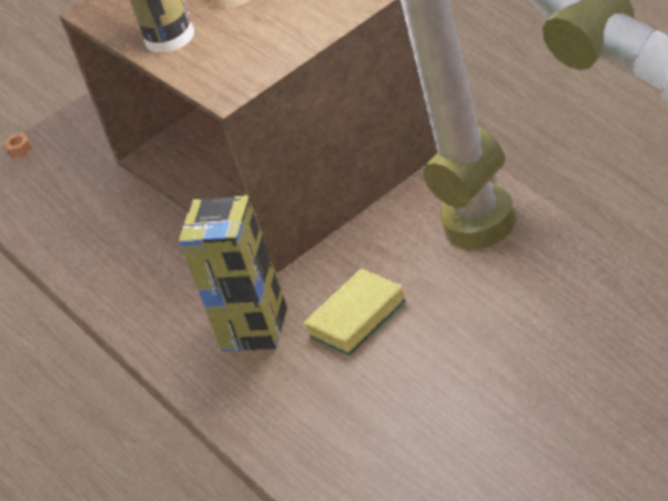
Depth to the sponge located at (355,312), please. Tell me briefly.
Estimated at 3.22 meters.
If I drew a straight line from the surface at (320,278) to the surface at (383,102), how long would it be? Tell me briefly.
Just about 0.24 meters.
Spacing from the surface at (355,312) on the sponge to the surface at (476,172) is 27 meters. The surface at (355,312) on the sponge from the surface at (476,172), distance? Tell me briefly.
It looks closer to 0.23 meters, so I'd double-check that 27 meters.
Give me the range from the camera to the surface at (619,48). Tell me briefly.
2.85 meters.
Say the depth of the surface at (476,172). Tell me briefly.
3.22 meters.
